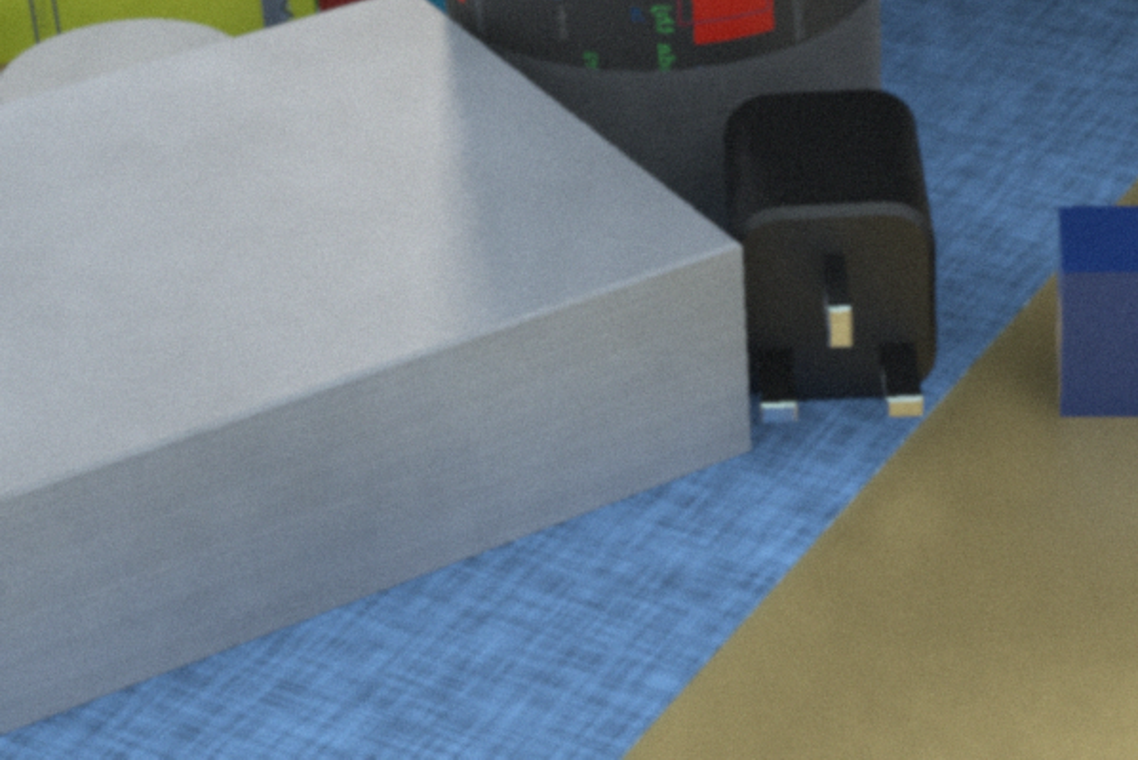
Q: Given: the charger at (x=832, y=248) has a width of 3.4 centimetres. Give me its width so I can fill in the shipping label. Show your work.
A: Actual size = 3.4 cm (given)
No estimate is needed, so the answer is 3.4 cm.
